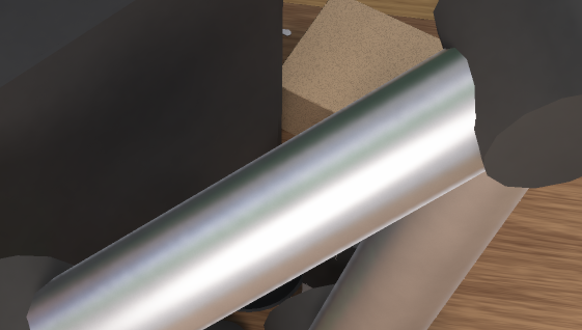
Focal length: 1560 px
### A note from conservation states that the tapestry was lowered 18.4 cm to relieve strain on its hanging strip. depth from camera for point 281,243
92.8 cm.

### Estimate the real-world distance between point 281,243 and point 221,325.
45.8 cm.

